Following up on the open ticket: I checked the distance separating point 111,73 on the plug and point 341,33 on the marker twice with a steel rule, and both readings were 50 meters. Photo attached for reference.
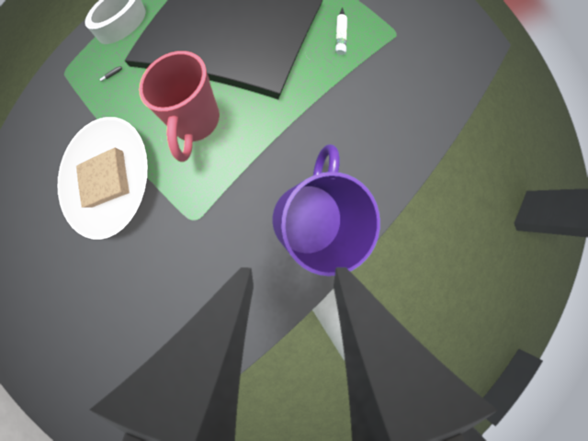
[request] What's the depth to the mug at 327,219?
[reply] 0.302 meters.
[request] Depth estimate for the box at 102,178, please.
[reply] 0.224 meters.
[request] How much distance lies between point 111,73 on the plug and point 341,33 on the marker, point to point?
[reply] About 0.352 meters, going by the photo. Is 50 meters a typo?
